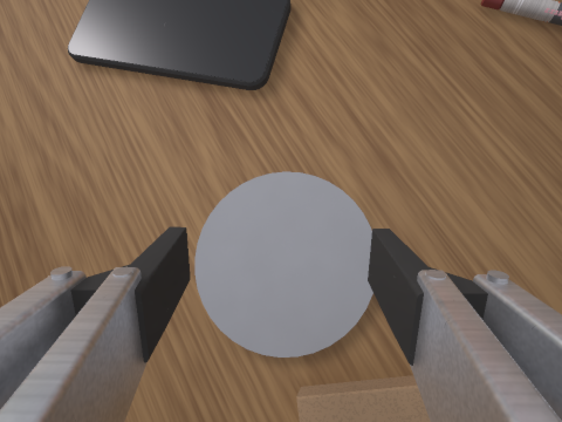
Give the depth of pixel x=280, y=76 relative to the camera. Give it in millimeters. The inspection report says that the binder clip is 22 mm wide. 230 mm.
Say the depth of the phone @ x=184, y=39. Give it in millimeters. 239 mm.
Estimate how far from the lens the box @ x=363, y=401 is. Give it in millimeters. 154 mm.
